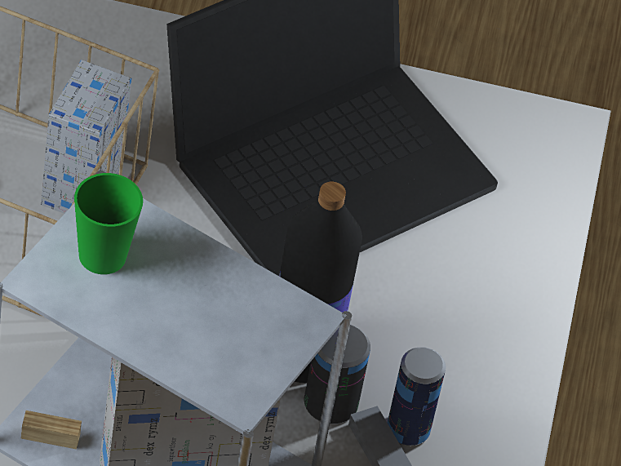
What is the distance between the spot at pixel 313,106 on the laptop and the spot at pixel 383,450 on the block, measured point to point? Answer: Taking depth into account, the spot at pixel 313,106 on the laptop and the spot at pixel 383,450 on the block are 0.55m apart.
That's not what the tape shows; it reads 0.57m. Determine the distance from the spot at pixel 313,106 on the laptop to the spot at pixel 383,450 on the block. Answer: The vector from the spot at pixel 313,106 on the laptop to the spot at pixel 383,450 on the block has a length of 0.57m.
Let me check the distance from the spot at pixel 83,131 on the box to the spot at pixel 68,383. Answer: A straight line from the spot at pixel 83,131 on the box to the spot at pixel 68,383 would be 0.32m long.
